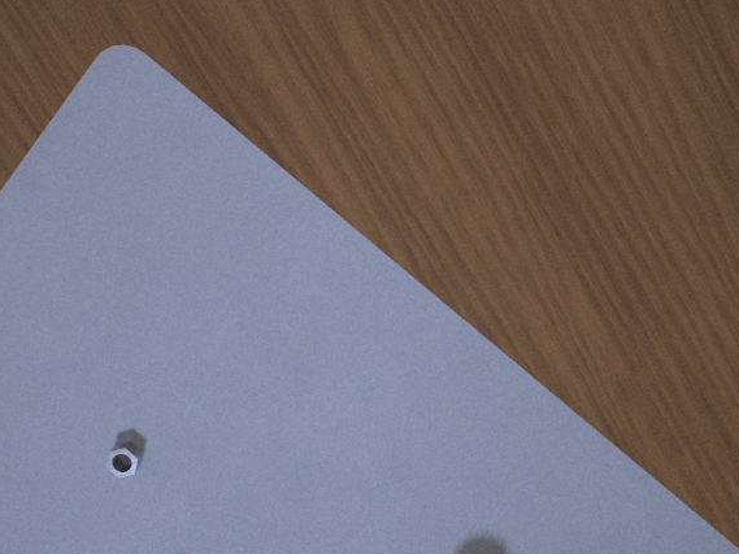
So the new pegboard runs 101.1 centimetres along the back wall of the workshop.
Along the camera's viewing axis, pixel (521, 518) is 29.2 centimetres out.
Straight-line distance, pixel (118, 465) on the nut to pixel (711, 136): 28.2 centimetres.
